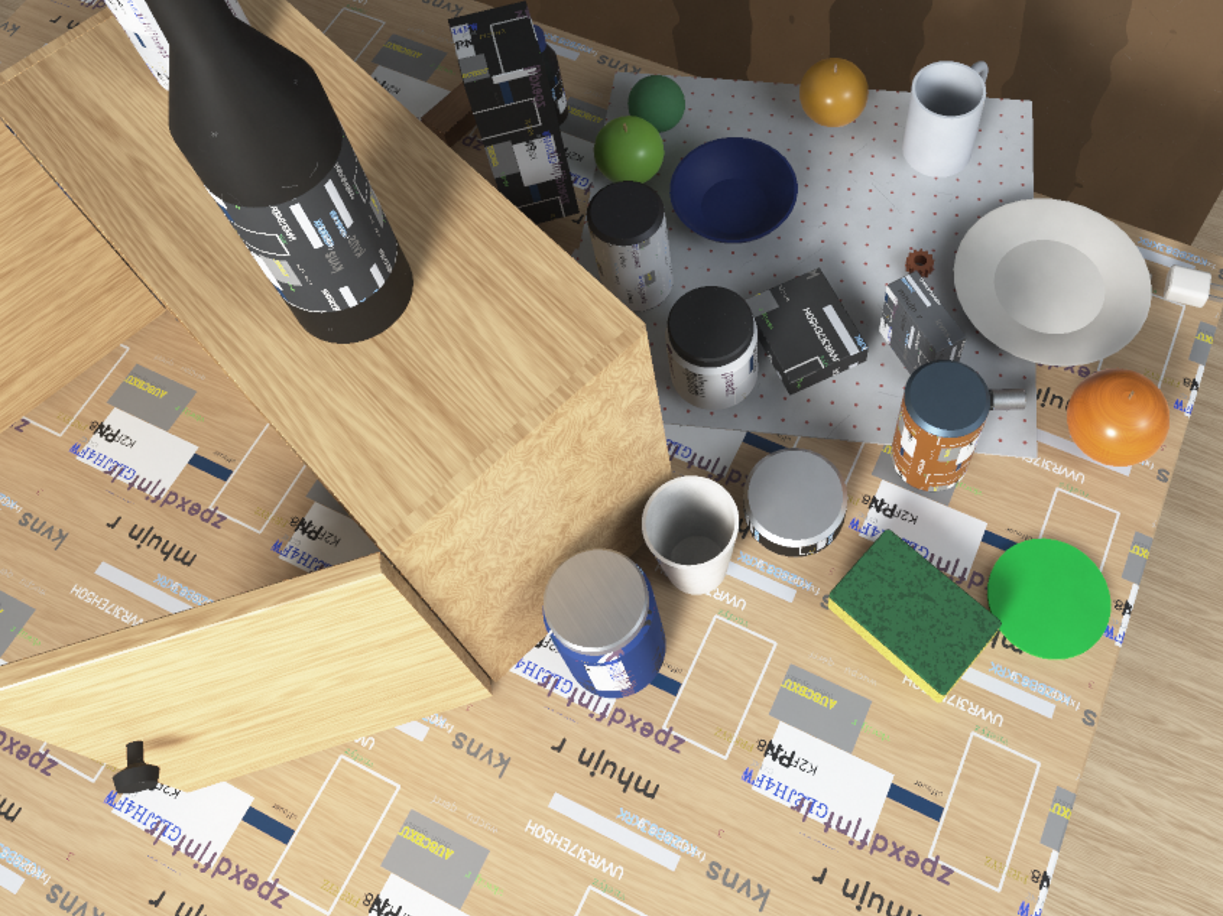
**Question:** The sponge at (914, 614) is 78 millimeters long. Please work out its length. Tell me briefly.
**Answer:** 78 millimeters end to end.

